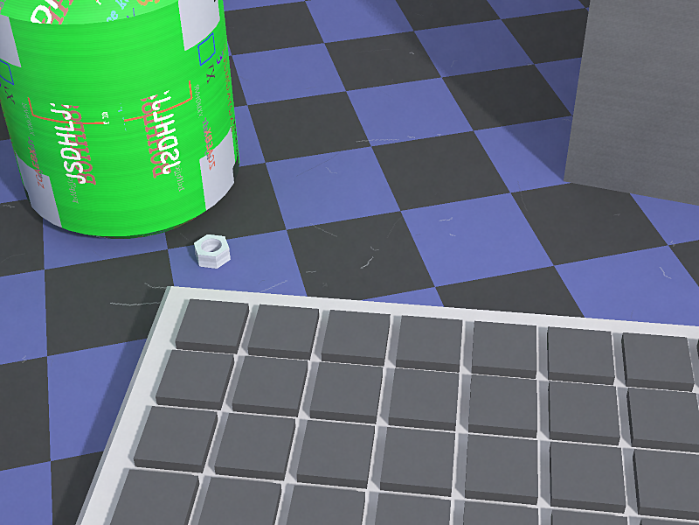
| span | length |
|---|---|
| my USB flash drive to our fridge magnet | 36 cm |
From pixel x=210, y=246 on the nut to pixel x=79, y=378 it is 6 cm.
